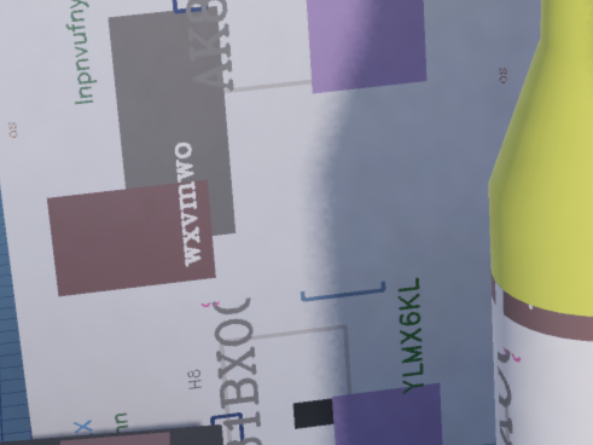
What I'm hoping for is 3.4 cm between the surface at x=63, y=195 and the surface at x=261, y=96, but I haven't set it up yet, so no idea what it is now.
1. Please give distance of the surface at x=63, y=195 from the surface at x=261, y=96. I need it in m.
0.066
